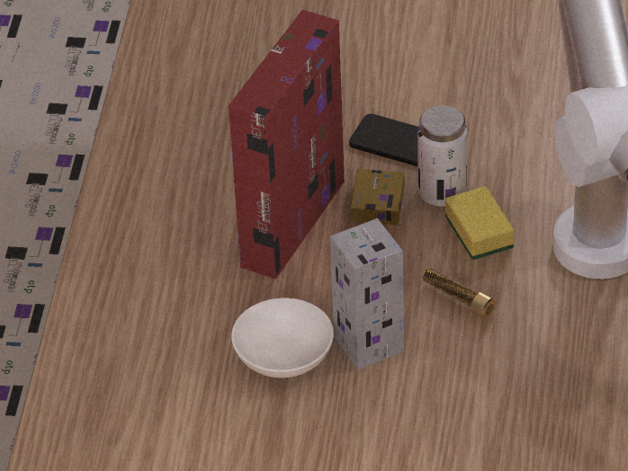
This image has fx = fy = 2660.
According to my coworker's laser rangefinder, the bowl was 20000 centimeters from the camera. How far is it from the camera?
I think there's been a mix-up: it looks like 344 centimeters, not 20000 centimeters.
